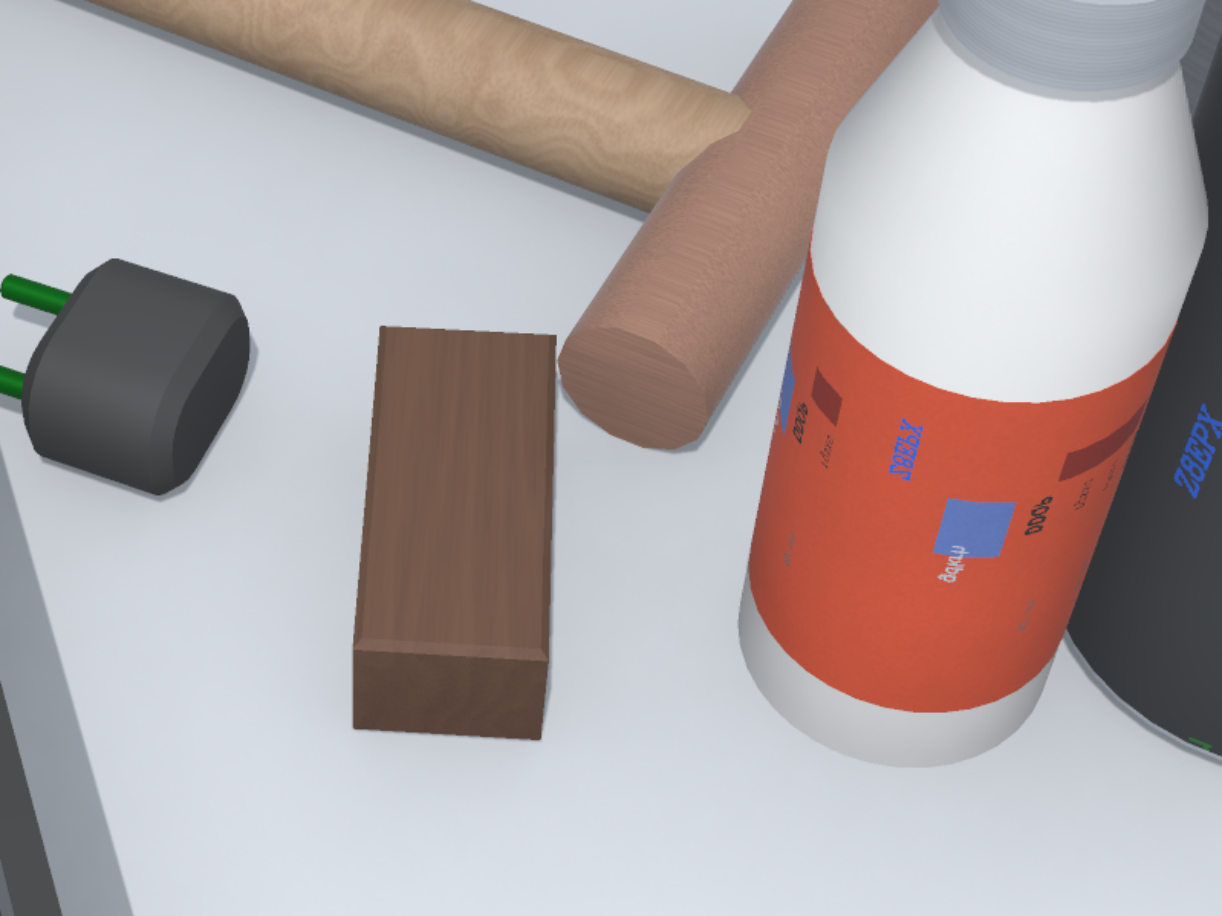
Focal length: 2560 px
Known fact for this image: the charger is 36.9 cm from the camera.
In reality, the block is 2.6 cm wide.
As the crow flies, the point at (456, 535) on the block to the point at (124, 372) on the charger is 5.5 cm.
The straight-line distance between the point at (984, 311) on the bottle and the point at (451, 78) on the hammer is 14.8 cm.
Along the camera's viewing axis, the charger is 36.9 cm out.
